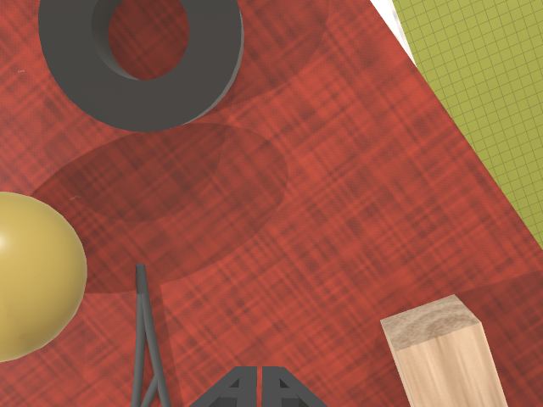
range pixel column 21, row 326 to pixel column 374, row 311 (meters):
0.128
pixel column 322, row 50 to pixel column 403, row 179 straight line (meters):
0.057
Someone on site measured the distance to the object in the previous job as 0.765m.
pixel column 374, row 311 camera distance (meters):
0.212
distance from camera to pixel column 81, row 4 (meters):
0.17
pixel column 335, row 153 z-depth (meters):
0.199
